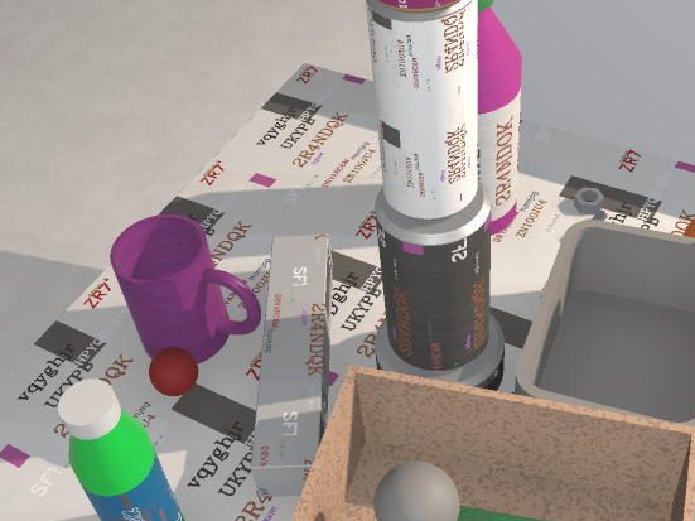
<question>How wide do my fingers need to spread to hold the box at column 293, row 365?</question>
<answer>0.044 m</answer>
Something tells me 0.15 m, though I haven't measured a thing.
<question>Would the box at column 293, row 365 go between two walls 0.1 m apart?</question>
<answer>yes</answer>
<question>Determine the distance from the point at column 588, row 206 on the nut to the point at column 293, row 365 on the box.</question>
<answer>0.27 m</answer>
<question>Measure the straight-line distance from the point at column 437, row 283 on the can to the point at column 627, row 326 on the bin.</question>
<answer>0.185 m</answer>
